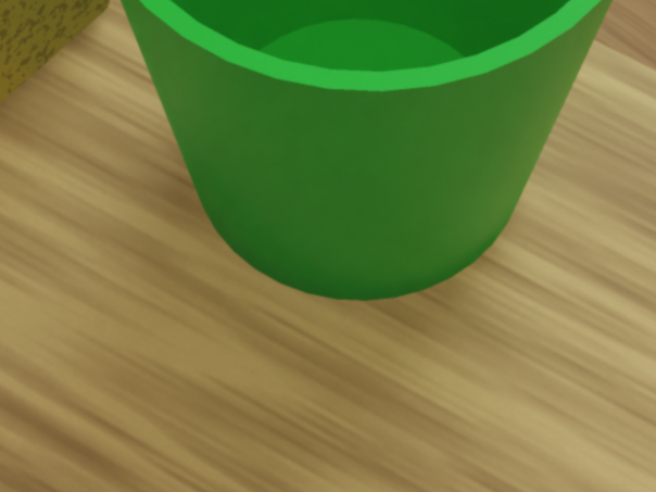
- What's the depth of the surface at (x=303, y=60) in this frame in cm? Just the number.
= 39.4
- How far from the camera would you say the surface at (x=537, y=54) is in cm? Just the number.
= 30.6
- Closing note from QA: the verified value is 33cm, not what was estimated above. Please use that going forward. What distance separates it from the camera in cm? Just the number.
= 33
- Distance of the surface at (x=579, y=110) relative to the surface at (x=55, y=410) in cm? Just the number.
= 11.1
